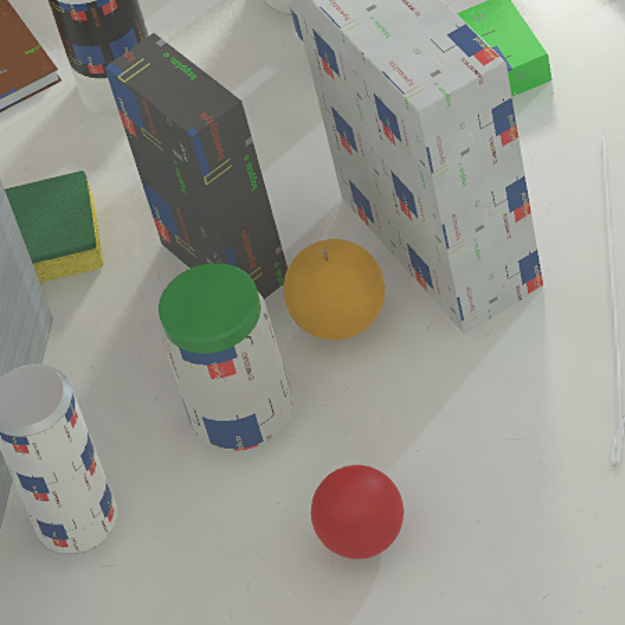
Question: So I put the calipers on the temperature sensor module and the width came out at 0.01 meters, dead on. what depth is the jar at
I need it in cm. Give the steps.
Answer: True size ≈ 6.6 cm
Edge pixels: (173, 374), (275, 340)
Apparent size = √((275 - 173)² + (374 - 340)²) = 108 px
Focal length ≈ 2730 px
Distance from the camera = focal length × true size / apparent size = 2730 × 6.6 / 108 = 166.8 cm
